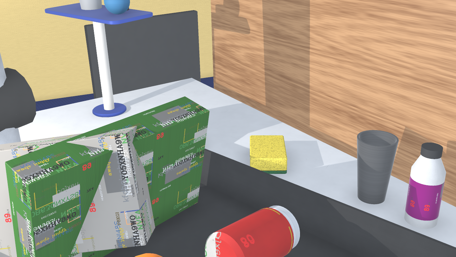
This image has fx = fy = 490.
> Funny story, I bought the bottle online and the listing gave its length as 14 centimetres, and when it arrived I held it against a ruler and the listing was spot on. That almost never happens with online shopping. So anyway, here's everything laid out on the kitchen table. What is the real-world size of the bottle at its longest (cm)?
14 centimetres.
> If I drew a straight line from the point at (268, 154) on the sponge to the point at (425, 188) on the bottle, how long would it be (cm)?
Approximately 31 centimetres.
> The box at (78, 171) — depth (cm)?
Approximately 62 centimetres.
